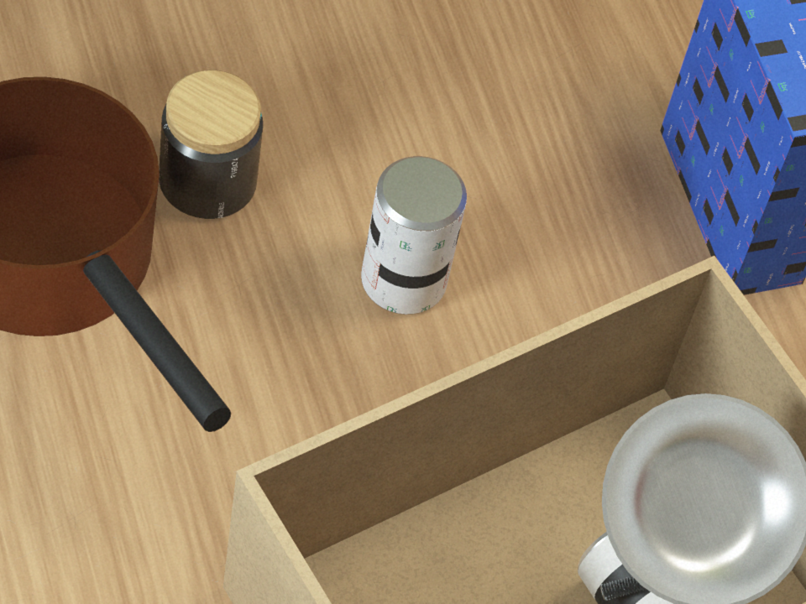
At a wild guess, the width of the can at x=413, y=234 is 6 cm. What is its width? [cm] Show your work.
Depth: about 181.1 cm
Opposite edges: (369, 225), (456, 245)
Size in the image = sqrt((456 - 369)^2 + (245 - 225)^2) = 89 px
Focal length: about 2470 px
Actual size = depth * size in the image / focal length = 181.1 * 89 / 2470 = 6.5 cm
